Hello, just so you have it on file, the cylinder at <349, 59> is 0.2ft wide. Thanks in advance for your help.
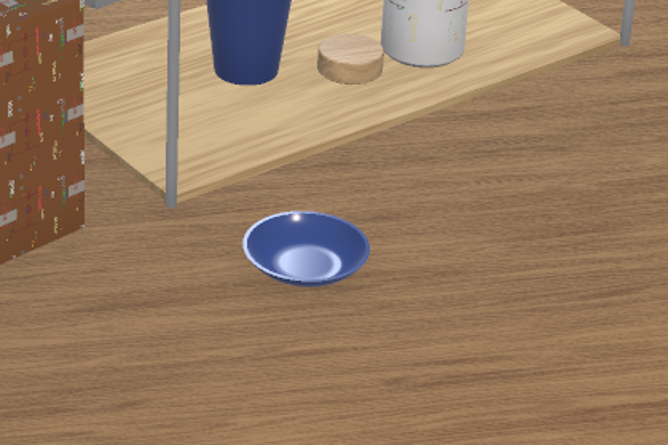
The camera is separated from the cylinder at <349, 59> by 6.8ft.
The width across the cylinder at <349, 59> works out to 0.2ft.
